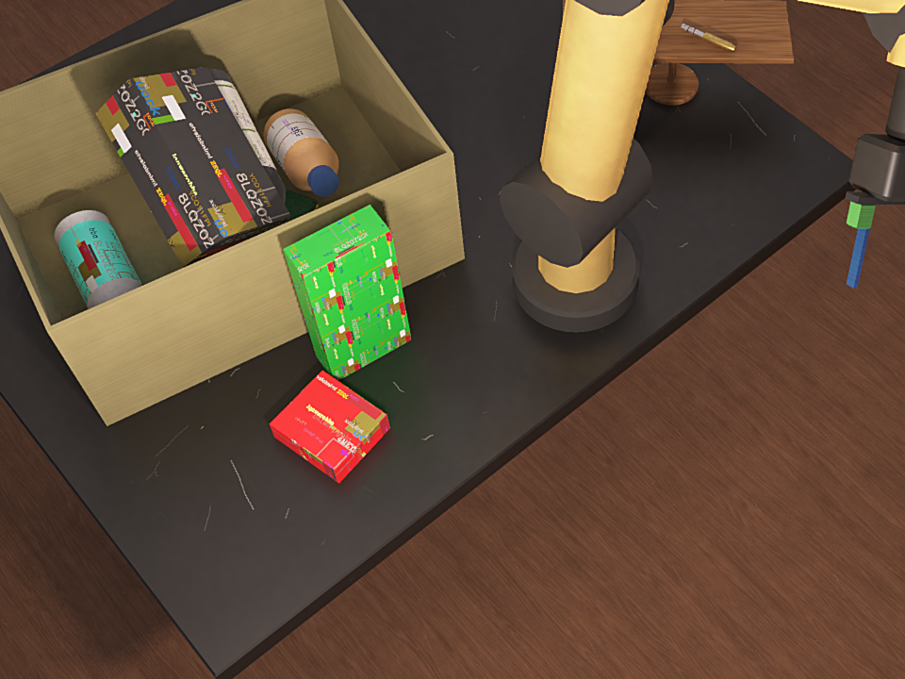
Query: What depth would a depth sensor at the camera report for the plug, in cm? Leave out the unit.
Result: 139
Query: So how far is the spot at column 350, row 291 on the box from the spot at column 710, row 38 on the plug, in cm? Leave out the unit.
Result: 51.6
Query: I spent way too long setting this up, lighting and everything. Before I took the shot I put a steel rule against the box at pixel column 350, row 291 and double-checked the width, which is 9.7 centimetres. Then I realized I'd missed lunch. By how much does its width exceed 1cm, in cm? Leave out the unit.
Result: 8.7
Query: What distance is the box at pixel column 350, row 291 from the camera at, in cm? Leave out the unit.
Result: 116.1
